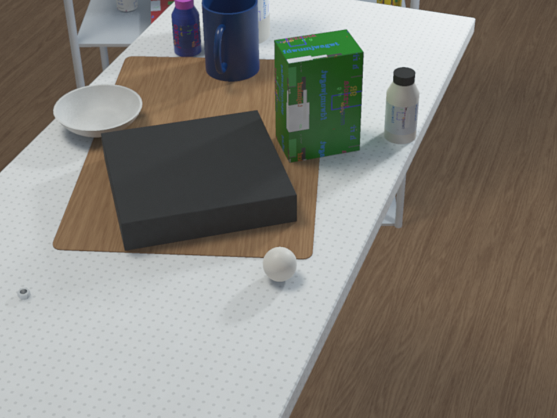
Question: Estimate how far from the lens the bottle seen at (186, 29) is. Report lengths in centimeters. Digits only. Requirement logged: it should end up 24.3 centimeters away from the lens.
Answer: 158.2

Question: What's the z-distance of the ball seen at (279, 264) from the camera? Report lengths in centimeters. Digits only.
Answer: 116.1

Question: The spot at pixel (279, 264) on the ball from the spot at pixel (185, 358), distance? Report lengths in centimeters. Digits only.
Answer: 15.7

